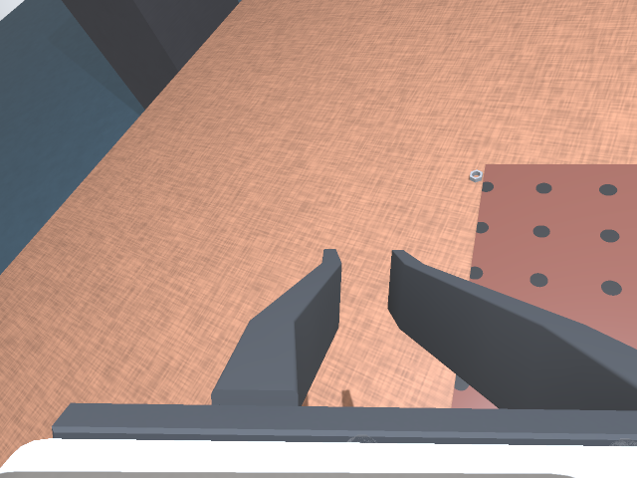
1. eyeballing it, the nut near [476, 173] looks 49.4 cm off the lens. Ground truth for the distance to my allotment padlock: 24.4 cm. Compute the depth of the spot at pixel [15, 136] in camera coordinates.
Approximately 214.5 cm.
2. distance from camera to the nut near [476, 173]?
That's 39.4 cm.
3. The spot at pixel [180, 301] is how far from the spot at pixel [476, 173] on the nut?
It's about 30.1 cm.
